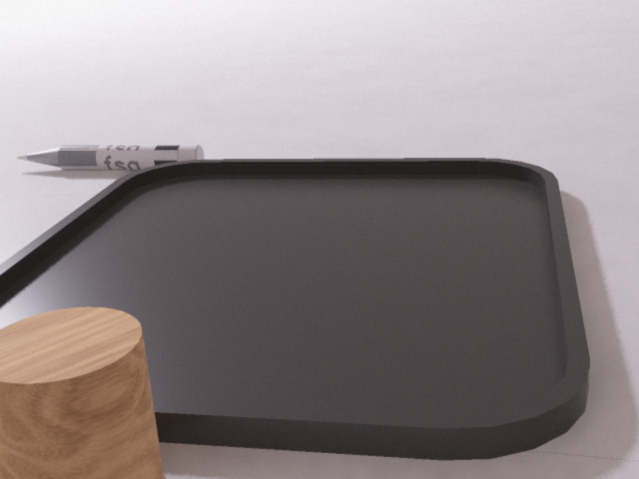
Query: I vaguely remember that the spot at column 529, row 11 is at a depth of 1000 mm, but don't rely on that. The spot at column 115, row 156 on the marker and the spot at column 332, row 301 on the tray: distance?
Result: 290 mm
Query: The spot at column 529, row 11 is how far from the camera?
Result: 1351 mm
